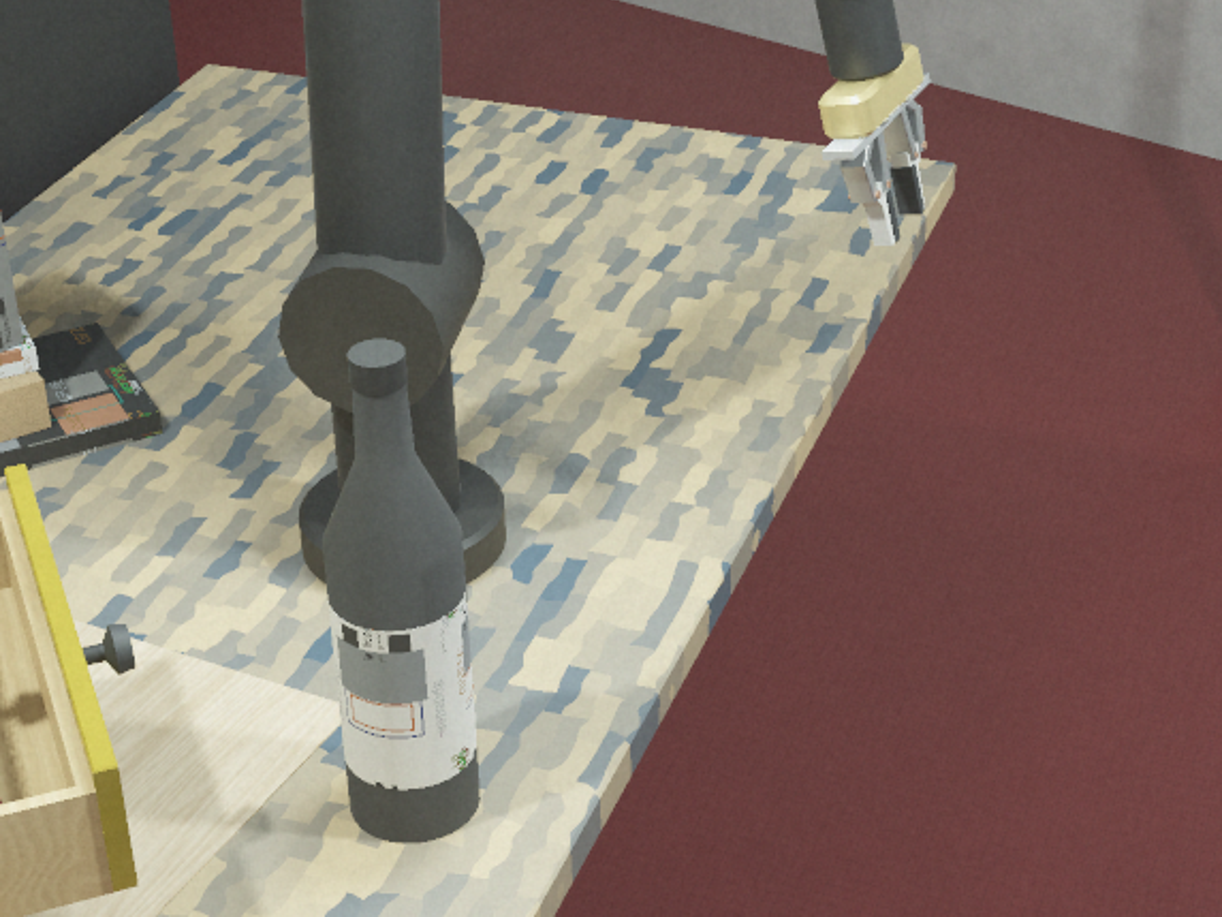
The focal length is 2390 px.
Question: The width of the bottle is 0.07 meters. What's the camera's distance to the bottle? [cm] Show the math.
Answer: Real size = 7.0 cm (your figure)
Edge pixels: (328, 596), (465, 586)
Size in pixels = √((465 - 328)² + (596 - 586)²) = 137 px
Distance = focal length × real size / size in pixels = 2390 × 7.0 / 137 = 122.1 cm
